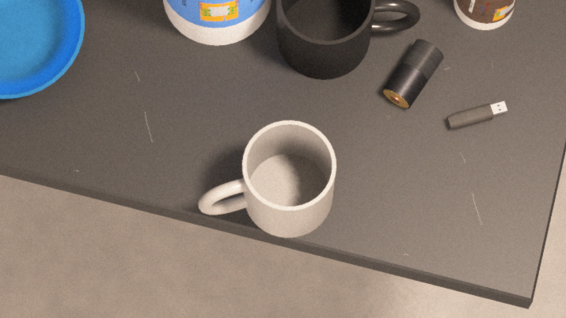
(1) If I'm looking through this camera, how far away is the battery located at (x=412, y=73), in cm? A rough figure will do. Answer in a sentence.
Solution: The depth at the battery located at (x=412, y=73) is 154 cm.
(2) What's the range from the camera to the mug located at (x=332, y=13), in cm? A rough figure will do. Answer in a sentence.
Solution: The camera sees the mug located at (x=332, y=13) at a depth of 158 cm.
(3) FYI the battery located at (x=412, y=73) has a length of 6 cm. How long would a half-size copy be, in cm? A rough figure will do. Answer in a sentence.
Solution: It works out to 3 cm.
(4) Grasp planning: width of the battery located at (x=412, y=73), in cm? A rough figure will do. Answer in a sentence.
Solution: The true width of the battery located at (x=412, y=73) is 3 cm.
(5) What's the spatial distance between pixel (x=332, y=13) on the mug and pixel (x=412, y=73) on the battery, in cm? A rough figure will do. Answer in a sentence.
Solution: From pixel (x=332, y=13) on the mug to pixel (x=412, y=73) on the battery it is 10 cm.
